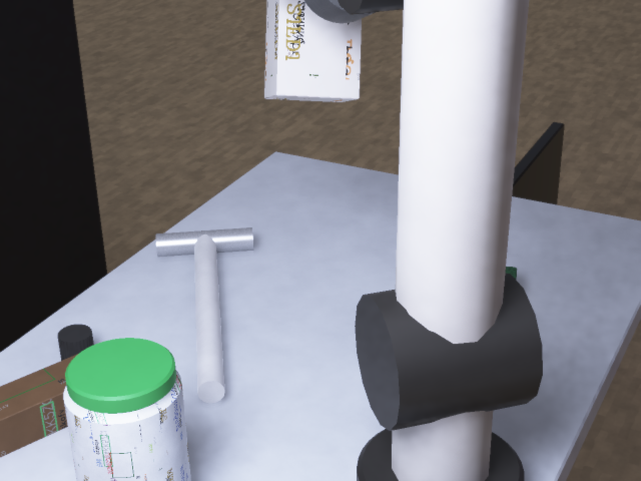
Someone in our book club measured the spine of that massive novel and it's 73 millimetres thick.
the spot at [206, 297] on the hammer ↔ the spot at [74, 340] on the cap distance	145 millimetres
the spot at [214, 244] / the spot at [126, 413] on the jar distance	461 millimetres
